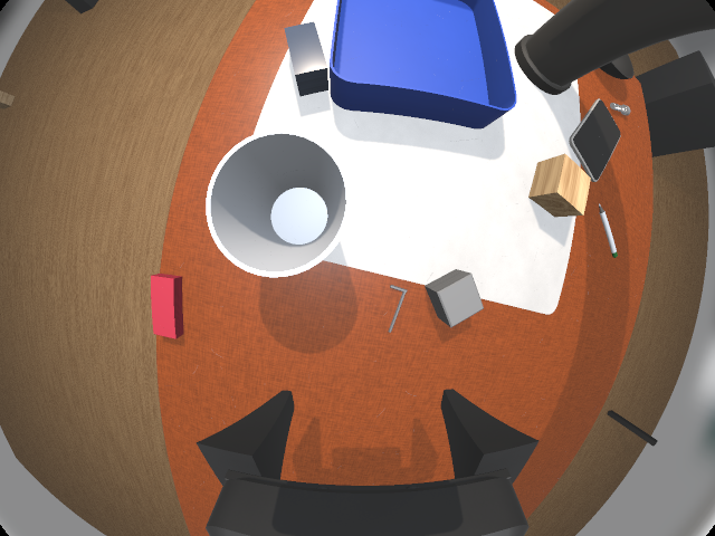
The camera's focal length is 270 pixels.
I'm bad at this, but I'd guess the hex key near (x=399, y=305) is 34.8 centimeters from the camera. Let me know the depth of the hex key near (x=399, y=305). 25.1 centimeters.
